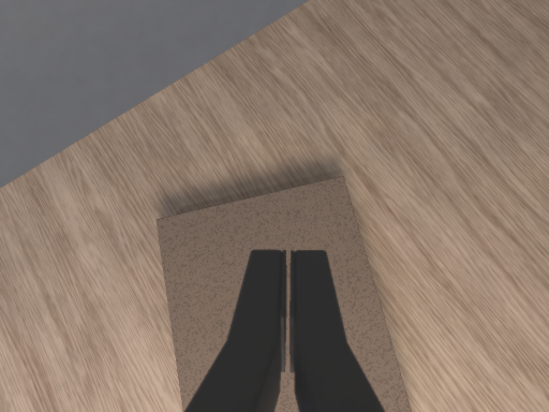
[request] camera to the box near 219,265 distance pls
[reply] 15.2 inches.
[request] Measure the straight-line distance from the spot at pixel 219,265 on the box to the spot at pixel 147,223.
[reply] 4.3 inches.
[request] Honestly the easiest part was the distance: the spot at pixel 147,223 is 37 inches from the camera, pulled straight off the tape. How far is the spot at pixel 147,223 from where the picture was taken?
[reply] 37 inches.
